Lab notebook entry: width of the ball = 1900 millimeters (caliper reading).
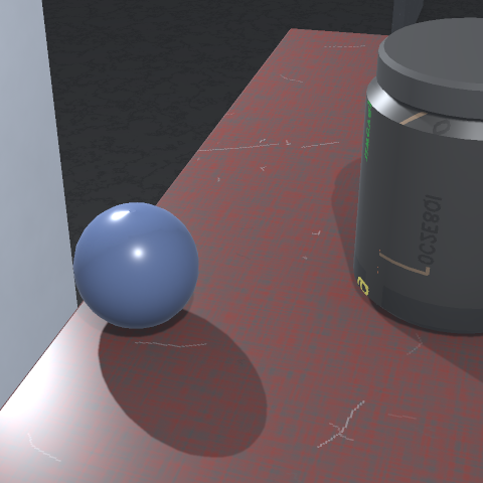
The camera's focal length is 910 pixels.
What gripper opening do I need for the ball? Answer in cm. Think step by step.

1900 millimeters can't be right, so I'll go by the picture.
Distance from the camera ≈ 38.6 cm
Endpoints: (92, 310), (181, 221)
Size in the image = sqrt((181 - 92)^2 + (310 - 221)^2) = 126 px
Physical size = distance from the camera * size in the image / focal length = 38.6 * 126 / 910 = 5.3 cm
